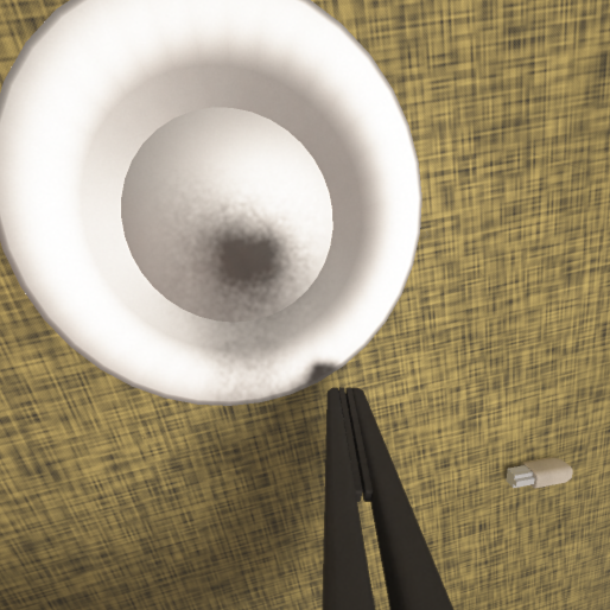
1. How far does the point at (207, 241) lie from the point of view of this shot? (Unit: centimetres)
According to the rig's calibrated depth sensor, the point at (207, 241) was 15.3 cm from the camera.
15.3 cm.
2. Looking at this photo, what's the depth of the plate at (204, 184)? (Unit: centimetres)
14.6 cm.
